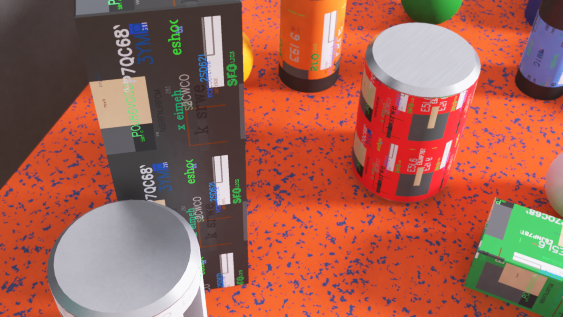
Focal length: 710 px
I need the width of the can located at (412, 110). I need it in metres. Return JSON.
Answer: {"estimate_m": 0.072}
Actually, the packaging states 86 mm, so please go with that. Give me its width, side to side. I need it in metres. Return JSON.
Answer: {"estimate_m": 0.086}
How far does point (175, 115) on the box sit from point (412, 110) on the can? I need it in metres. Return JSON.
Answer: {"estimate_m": 0.201}
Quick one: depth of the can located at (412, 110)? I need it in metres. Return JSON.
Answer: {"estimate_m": 0.532}
